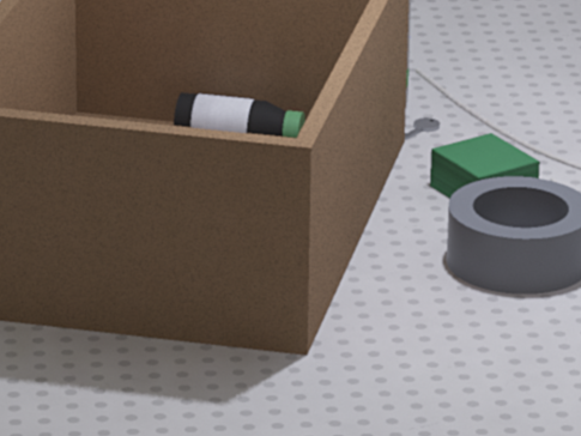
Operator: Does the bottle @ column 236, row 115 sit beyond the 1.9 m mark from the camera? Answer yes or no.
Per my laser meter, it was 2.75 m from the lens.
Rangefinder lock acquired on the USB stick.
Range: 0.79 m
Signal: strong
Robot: Yes
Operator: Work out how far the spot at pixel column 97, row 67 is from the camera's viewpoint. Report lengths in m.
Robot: 2.82
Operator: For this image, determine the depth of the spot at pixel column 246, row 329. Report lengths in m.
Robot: 2.45
